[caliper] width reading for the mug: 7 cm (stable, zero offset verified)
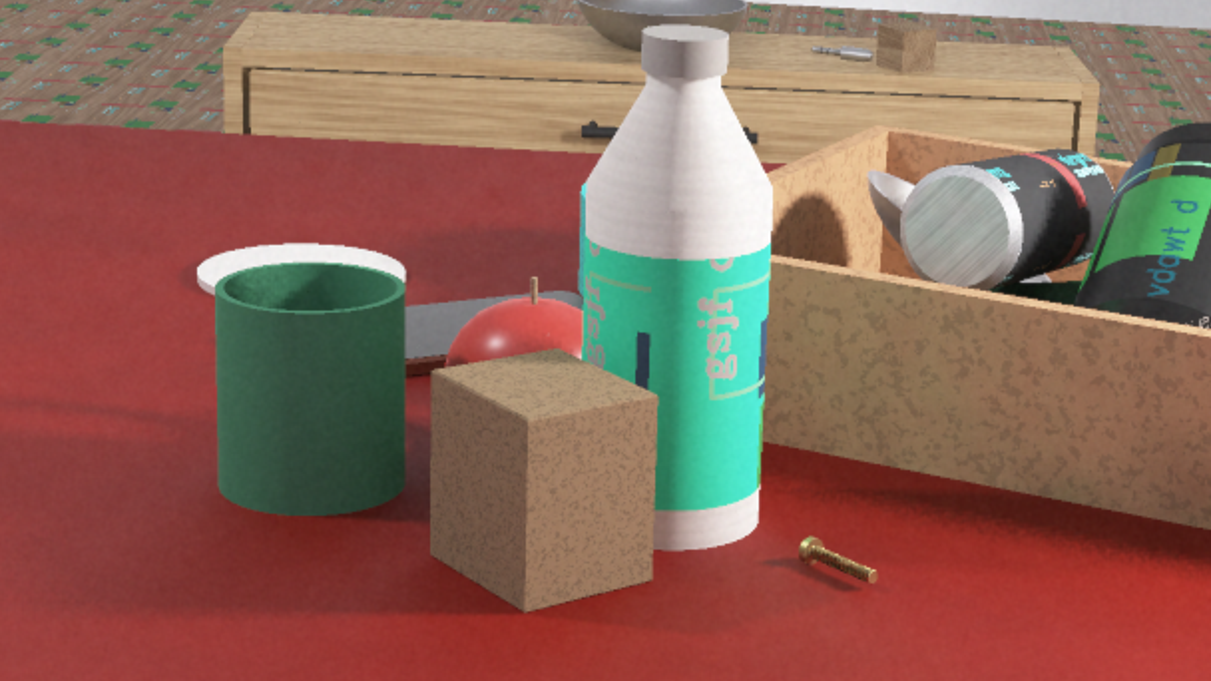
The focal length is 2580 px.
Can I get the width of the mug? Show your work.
Actual size = 7.0 cm (given)
No estimate is needed, so the answer is 7.0 cm.
